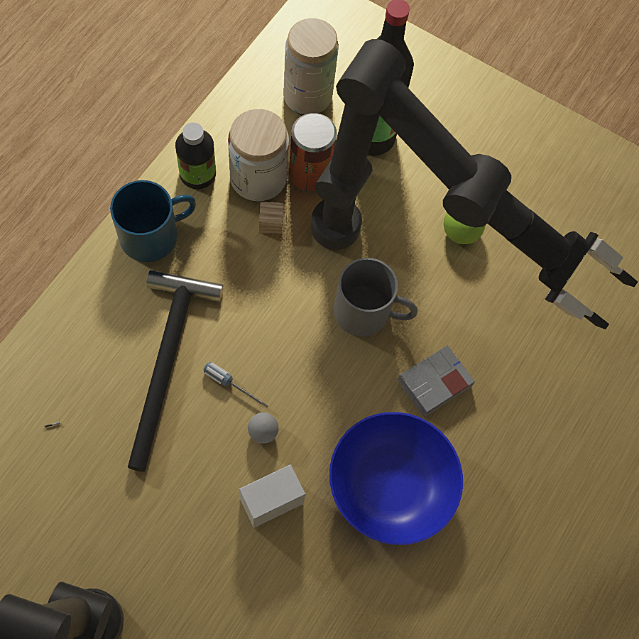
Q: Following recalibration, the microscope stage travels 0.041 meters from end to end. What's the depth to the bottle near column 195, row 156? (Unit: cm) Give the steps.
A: Physical span ≈ 5.5 cm
Endpoints: (176, 158), (214, 153)
Span in pixels = √((214 − 176)² + (158 − 153)²) = 38 px
Focal length ≈ 940 px
Distance = focal length × physical span / span in pixels = 940 × 5.5 / 38 = 136.1 cm
